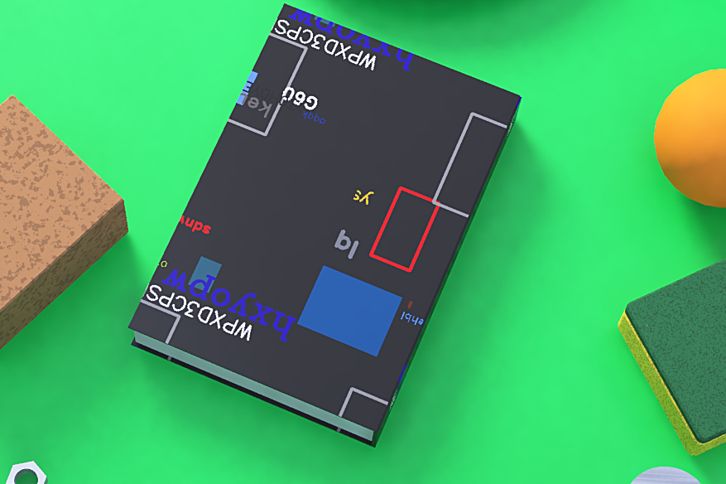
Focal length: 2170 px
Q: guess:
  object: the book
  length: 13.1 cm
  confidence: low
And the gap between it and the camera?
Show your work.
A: Actual span ≈ 17.9 cm
Endpoints: (248, 394), (397, 47)
Apparent span = √((397 - 248)² + (394 - 47)²) = 378 px
Distance = focal length × actual span / apparent span = 2170 × 17.9 / 378 = 102.8 cm
